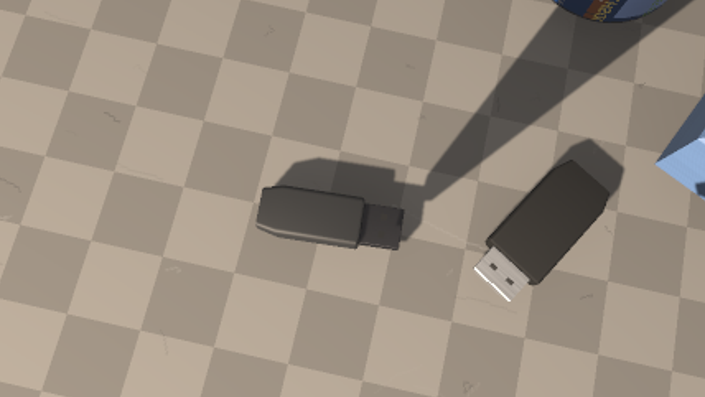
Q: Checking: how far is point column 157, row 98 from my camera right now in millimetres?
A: ~185 millimeters.
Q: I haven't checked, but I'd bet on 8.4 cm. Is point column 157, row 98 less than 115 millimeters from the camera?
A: No.
